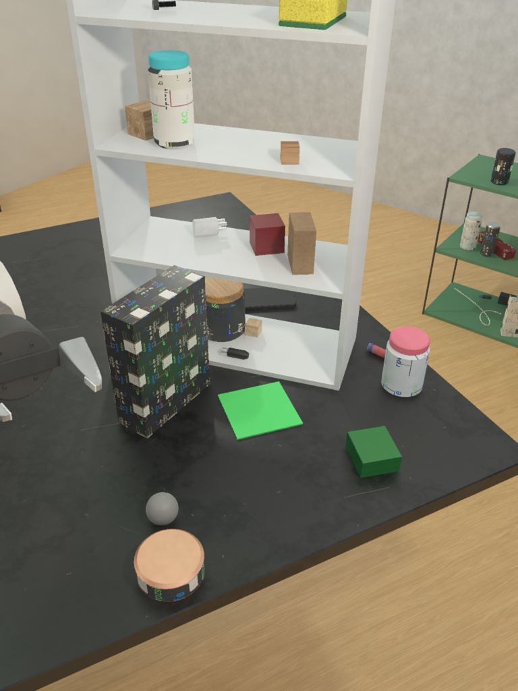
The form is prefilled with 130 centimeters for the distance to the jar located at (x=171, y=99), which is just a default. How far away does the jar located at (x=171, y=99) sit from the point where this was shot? 92.5 centimeters
